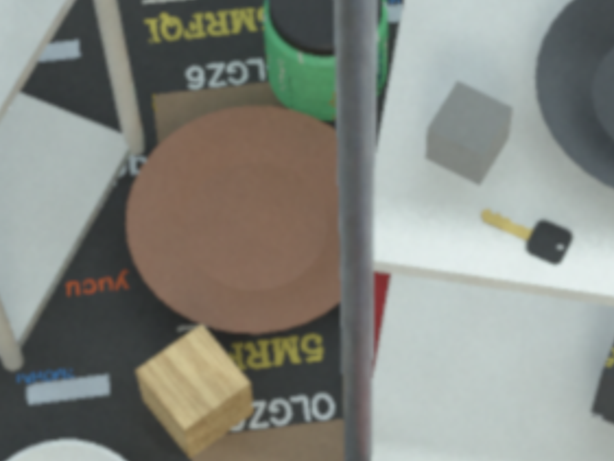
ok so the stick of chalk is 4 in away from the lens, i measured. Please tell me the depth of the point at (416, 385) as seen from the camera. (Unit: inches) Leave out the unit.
56
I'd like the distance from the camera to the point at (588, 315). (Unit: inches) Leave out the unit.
56.8
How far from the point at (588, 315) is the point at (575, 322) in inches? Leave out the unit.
0.4
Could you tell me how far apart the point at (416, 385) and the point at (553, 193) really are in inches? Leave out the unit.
12.9
